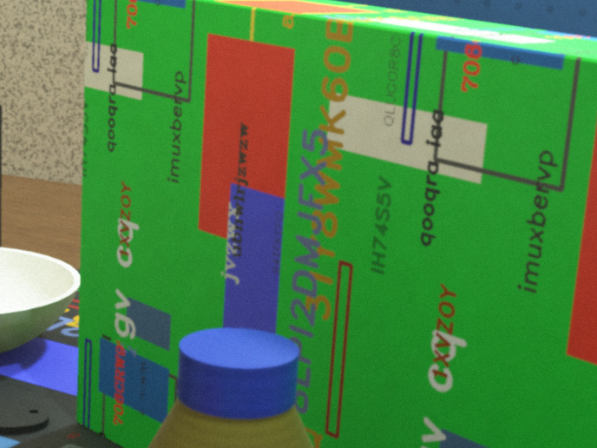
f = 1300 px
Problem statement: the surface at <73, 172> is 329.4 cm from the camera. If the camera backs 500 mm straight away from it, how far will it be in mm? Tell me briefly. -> Going by the figure you gave, it's 3794 mm.
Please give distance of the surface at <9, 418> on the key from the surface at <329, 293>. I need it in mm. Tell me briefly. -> It comes to 142 mm.
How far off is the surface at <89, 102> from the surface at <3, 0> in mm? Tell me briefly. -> It comes to 2970 mm.
